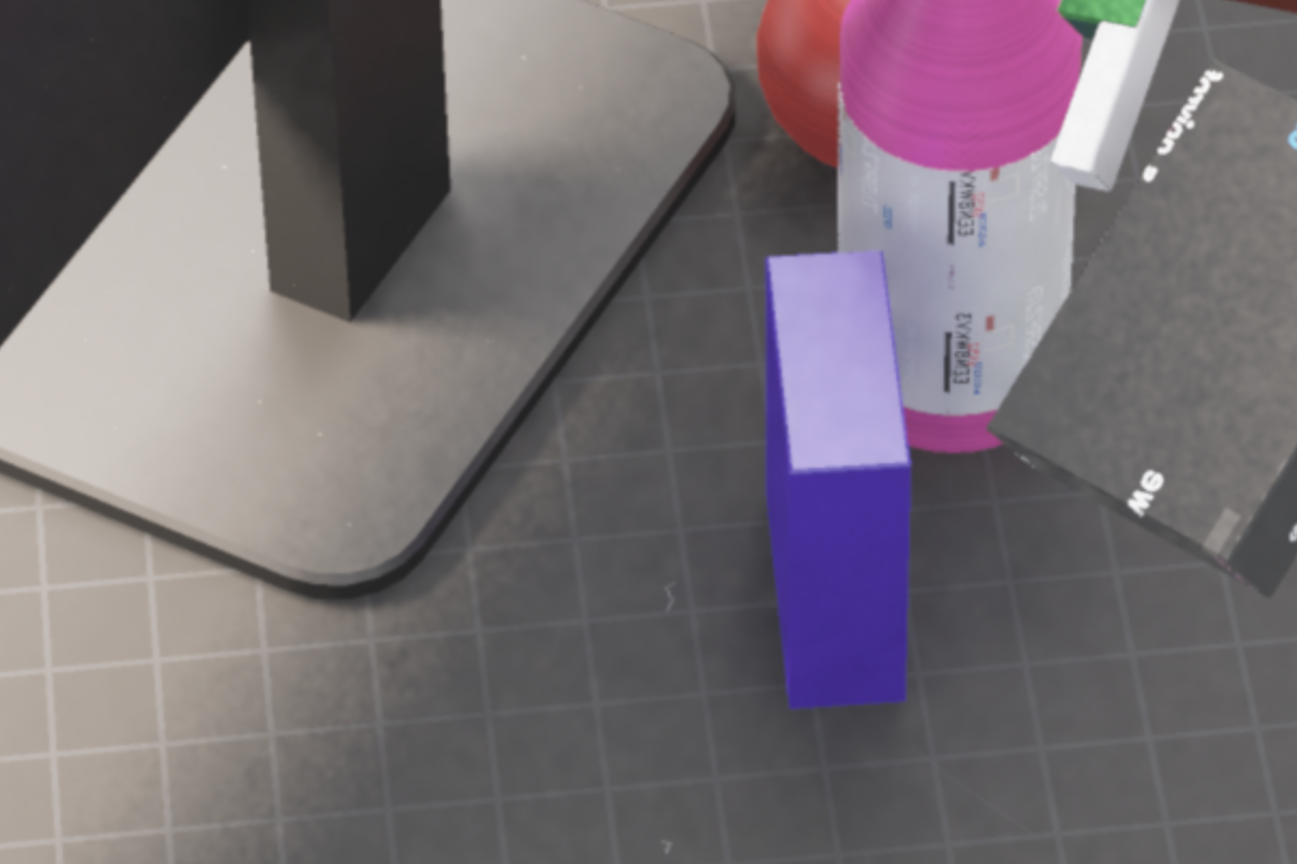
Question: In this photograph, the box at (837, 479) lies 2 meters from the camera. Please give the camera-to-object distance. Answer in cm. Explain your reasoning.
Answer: Distance = 200.0 cm (your figure)
There's nothing to calculate: the depth is 200.0 cm.
